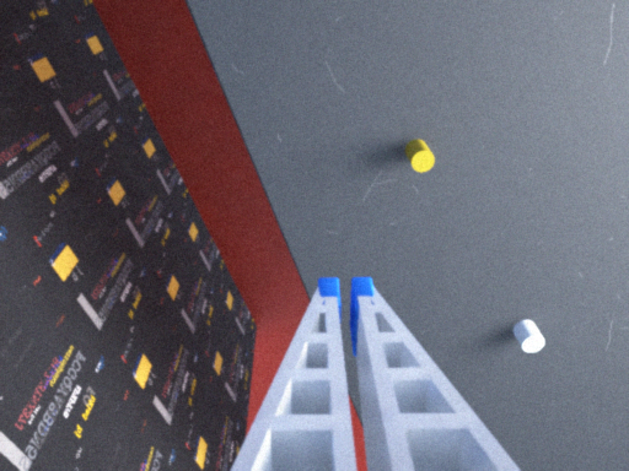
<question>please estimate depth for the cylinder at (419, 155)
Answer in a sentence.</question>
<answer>It's 37.5 cm away.</answer>
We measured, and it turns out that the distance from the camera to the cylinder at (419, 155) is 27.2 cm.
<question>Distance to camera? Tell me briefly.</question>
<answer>Using the given value, 27.2 cm.</answer>
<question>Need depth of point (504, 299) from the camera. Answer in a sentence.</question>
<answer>The depth is 35.3 cm.</answer>
